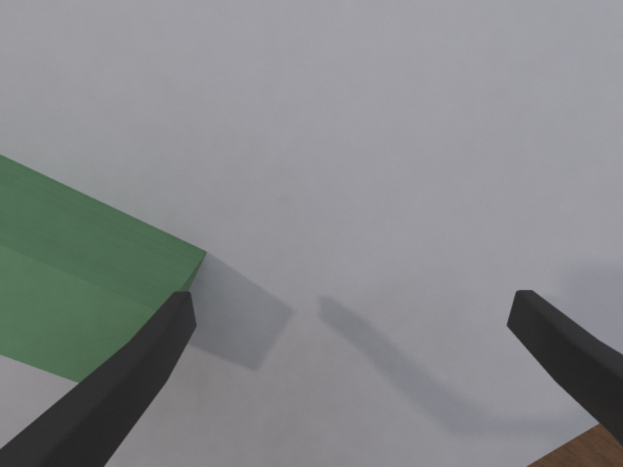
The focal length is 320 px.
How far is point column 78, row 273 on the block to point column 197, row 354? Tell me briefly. Estimated: 8.1 cm.
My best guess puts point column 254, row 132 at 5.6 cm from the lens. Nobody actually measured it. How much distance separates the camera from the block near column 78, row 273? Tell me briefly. Approximately 9.1 cm.
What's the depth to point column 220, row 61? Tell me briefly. 10.7 cm from the camera.
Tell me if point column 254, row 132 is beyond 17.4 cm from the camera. no
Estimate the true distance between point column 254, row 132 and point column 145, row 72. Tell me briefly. Just about 4.1 cm.
